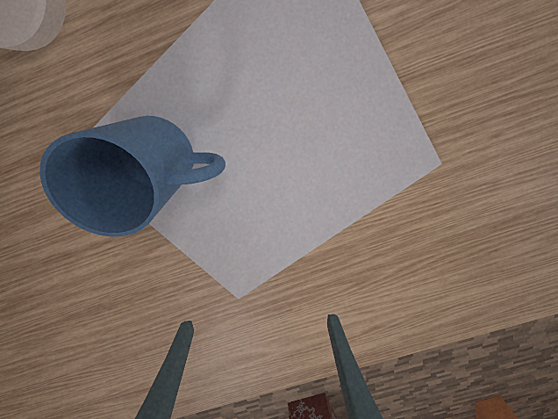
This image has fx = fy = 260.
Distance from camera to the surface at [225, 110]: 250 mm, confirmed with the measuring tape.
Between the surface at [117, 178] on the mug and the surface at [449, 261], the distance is 410 mm.
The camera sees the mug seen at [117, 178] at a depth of 246 mm.
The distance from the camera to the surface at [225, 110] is 250 mm.
